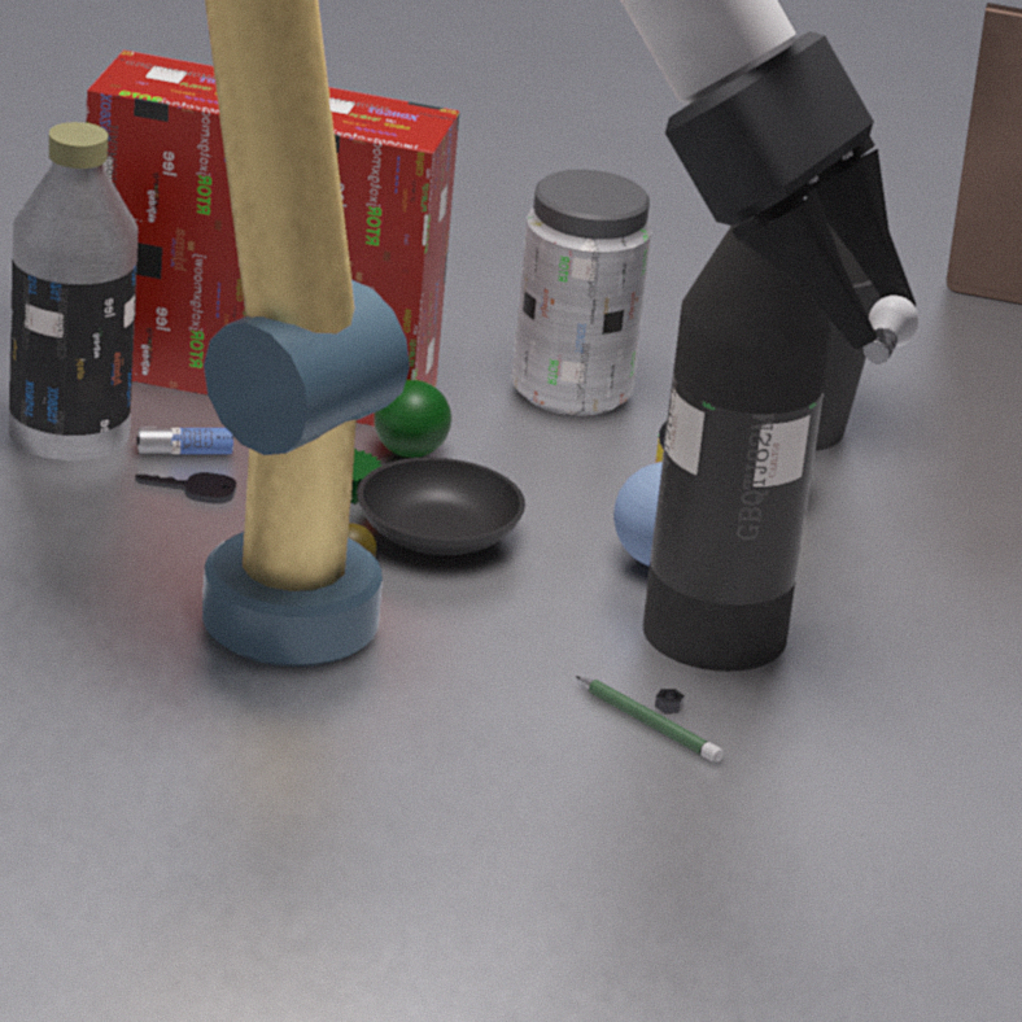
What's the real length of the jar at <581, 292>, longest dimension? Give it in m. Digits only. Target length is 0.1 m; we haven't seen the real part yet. 0.14
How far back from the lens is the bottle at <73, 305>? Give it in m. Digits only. 1.9
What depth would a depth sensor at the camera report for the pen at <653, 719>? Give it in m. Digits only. 1.79
